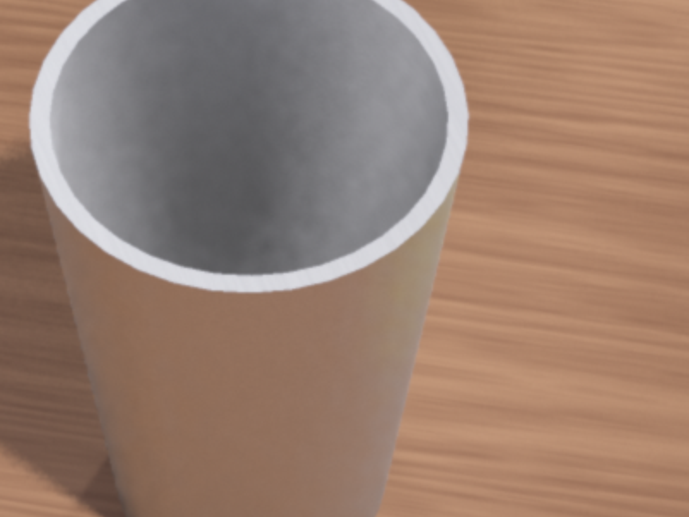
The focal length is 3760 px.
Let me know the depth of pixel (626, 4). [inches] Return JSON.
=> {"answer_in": 28.3}
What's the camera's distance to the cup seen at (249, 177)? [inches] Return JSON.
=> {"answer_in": 24.7}
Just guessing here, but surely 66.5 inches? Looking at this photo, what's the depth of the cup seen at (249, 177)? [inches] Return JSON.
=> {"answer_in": 24.7}
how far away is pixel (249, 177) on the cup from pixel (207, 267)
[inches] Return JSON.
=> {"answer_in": 0.9}
